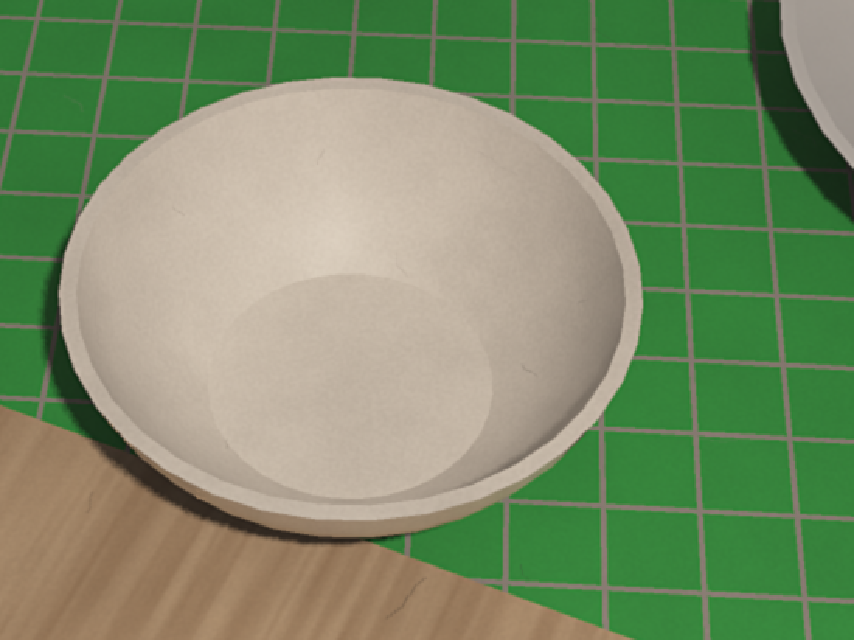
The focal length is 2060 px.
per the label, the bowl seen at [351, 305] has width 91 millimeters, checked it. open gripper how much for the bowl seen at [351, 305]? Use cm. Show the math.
Actual size ≈ 9.1 cm (given)
There's nothing to calculate: the width is 9.1 cm.
